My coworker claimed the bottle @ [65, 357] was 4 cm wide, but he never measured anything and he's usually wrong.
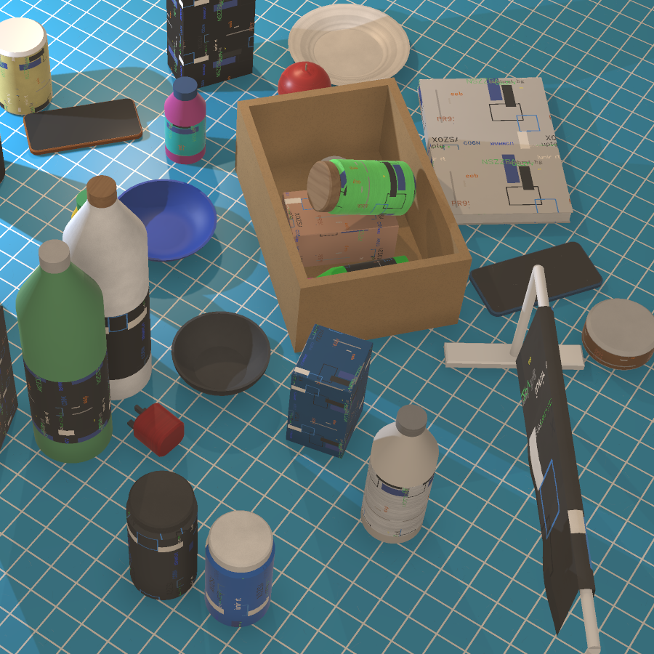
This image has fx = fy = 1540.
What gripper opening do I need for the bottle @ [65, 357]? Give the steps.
Depth ≈ 156.9 cm
Edge pixels: (22, 357), (106, 345)
Span in the image = √((106 − 22)² + (357 − 345)²) = 85 px
True span = depth × span in the image ÷ focal length = 156.9 × 85 ÷ 1540 = 8.7 cm
